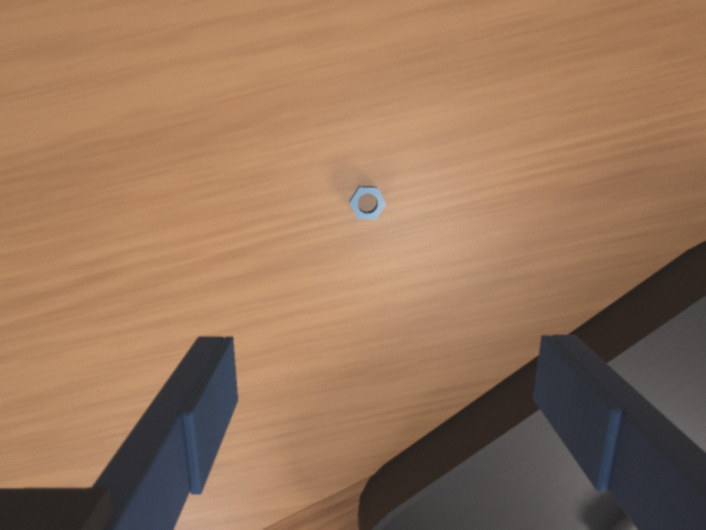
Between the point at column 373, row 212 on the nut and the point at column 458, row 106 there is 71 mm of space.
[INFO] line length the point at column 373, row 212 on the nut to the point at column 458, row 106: 71 mm
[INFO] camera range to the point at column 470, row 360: 281 mm
